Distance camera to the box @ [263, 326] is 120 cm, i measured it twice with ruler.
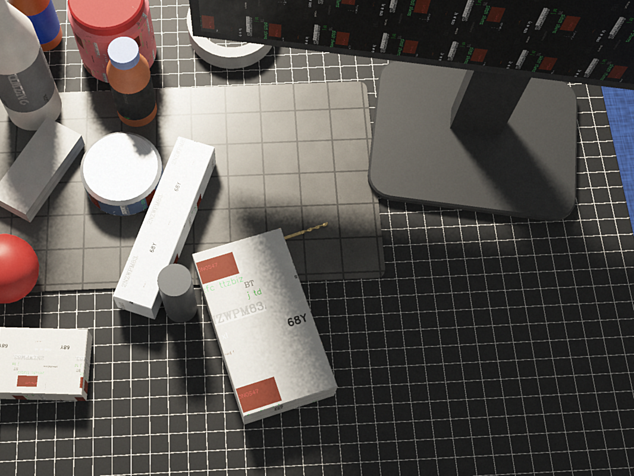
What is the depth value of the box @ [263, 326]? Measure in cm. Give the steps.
Distance from the camera: about 120.0 cm, as given
So the depth is 120.0 cm.
